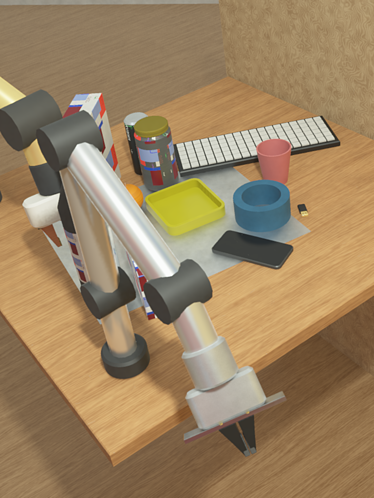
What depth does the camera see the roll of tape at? 1.28 meters
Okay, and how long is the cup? 0.09 meters
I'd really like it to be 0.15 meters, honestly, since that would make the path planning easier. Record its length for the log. 0.09 meters
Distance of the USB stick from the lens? 1.33 meters
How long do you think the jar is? 0.15 meters
